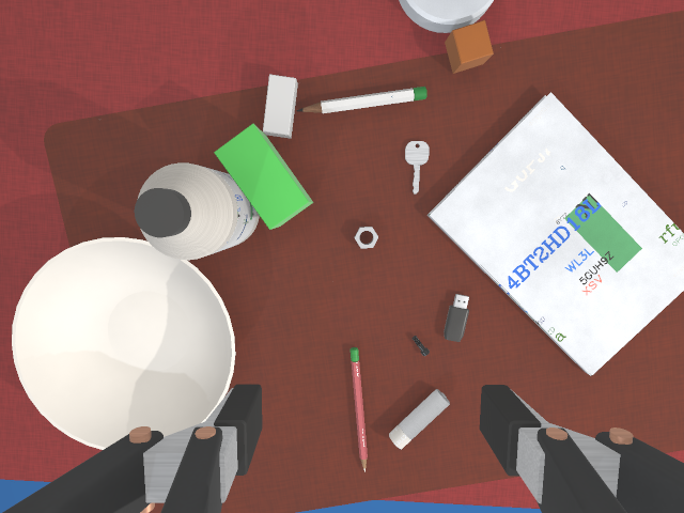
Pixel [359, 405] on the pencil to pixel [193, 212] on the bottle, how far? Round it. about 25 centimeters
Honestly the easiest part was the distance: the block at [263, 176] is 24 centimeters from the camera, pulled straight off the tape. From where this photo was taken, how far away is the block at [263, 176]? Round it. 24 centimeters
